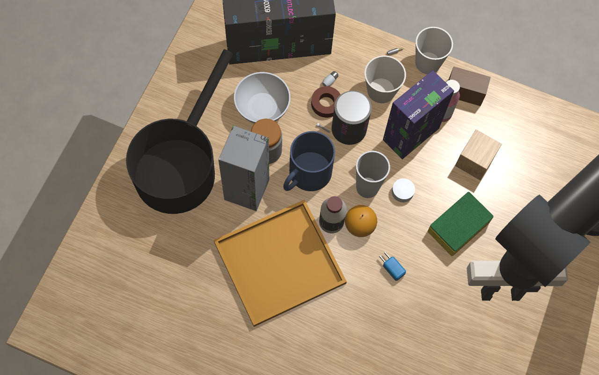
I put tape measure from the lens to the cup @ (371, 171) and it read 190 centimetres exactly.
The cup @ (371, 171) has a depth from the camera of 190 centimetres.
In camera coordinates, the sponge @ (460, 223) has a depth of 186 centimetres.
